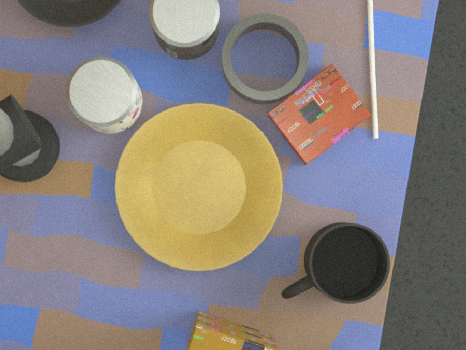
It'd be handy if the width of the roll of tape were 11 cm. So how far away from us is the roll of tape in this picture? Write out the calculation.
Real size ~ 9.5 cm
Endpoints: (221, 58), (308, 58)
Size in pixels = 308 - 221 = 87 px
Focal length ~ 1160 px
Depth = focal length * real size / size in pixels = 1160 * 9.5 / 87 = 126.7 cm
